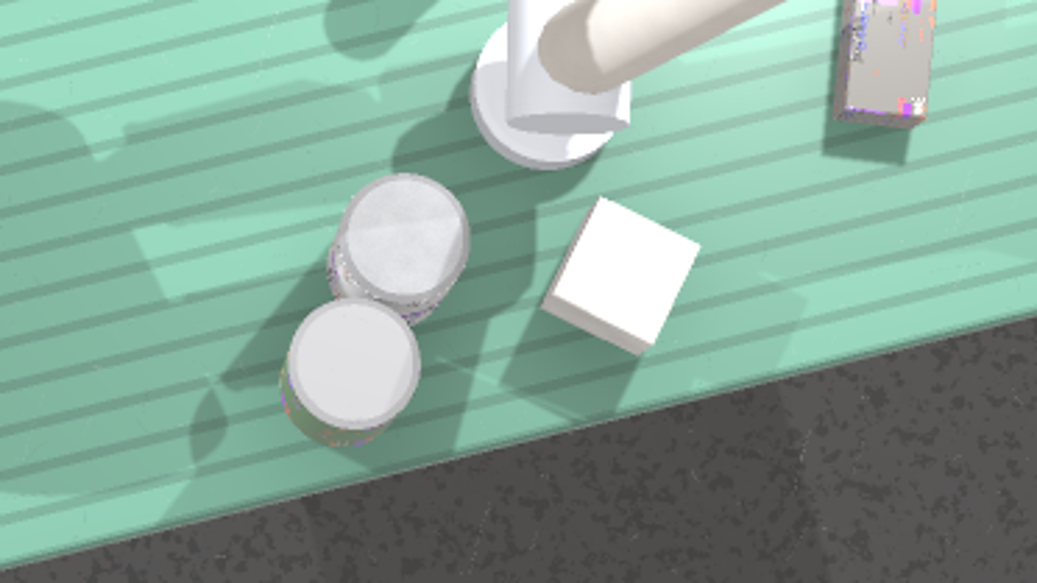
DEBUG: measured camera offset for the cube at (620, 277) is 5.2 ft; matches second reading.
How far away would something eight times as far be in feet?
41.6
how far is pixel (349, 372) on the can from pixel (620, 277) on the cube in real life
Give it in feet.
0.5
